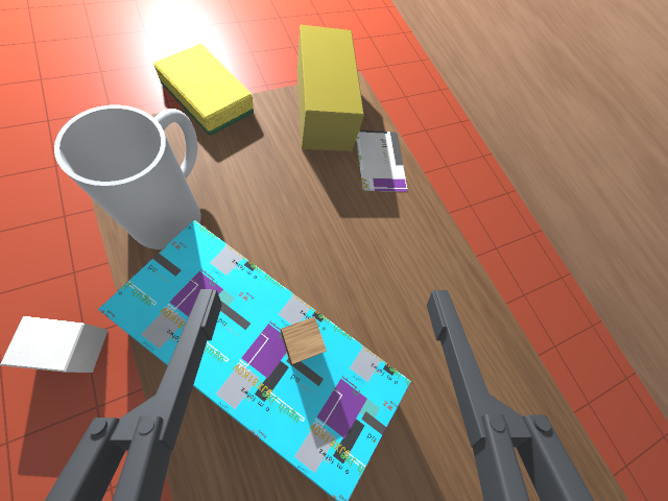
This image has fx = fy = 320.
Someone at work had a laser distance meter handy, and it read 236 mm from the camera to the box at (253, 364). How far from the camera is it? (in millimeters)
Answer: 236 mm
